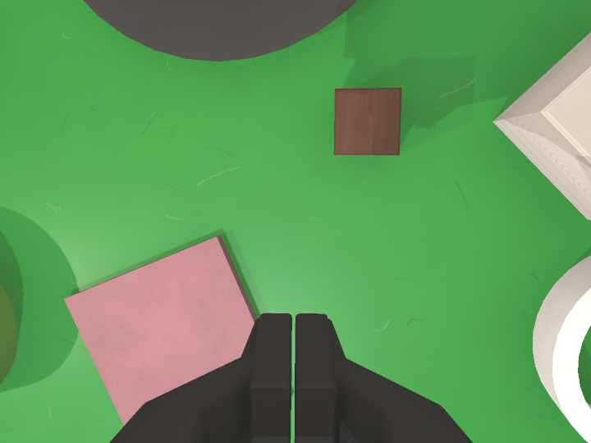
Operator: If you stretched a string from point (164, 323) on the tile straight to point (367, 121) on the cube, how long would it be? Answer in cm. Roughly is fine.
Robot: 14cm.
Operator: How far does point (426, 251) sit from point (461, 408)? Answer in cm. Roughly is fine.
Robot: 8cm.
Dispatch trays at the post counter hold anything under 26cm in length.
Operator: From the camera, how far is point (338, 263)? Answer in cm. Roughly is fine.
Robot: 23cm.
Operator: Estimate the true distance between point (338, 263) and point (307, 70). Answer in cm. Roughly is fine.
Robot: 9cm.
